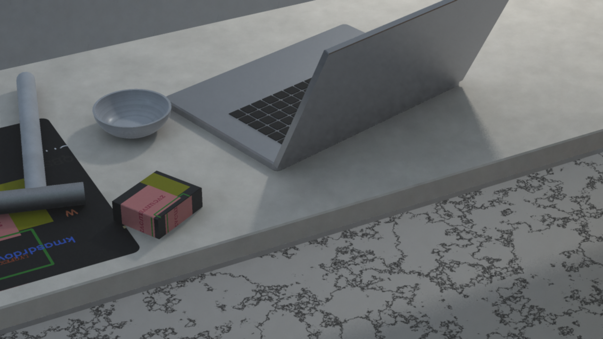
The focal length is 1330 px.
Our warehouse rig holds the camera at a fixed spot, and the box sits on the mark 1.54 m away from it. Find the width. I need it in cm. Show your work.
Distance = 154.0 cm (given)
Edge pixels: (127, 226), (186, 182)
Apparent span = sqrt((186 - 127)^2 + (226 - 182)^2) = 74 px
True span = distance * apparent span / focal length = 154.0 * 74 / 1330 = 8.6 cm
